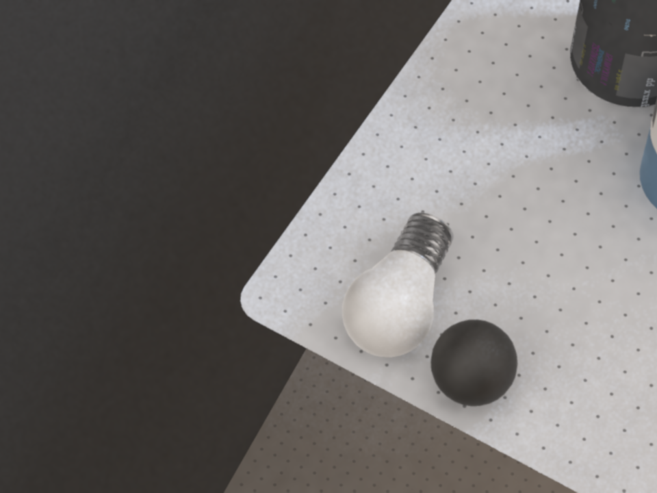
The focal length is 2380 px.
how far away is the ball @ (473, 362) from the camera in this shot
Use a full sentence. The camera is separated from the ball @ (473, 362) by 1146 mm.
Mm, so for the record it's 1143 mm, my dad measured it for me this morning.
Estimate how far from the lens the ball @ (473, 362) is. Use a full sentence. The ball @ (473, 362) is at a depth of 1143 mm.
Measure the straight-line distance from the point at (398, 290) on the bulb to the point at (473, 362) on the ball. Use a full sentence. Going straight from the point at (398, 290) on the bulb to the point at (473, 362) on the ball covers 52 mm.
